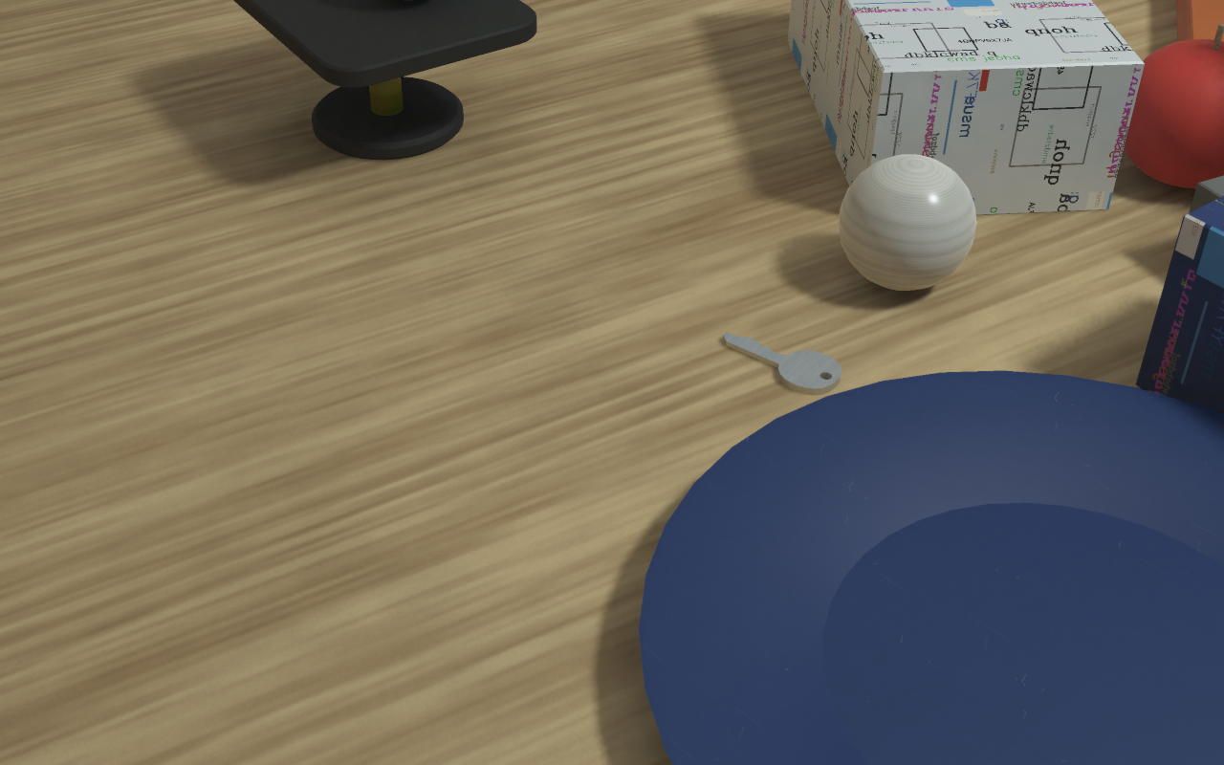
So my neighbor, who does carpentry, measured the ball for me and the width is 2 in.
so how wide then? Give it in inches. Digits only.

2

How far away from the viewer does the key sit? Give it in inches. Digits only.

22

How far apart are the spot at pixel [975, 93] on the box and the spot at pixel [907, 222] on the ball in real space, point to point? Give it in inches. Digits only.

3

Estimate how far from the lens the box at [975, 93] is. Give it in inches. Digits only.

24

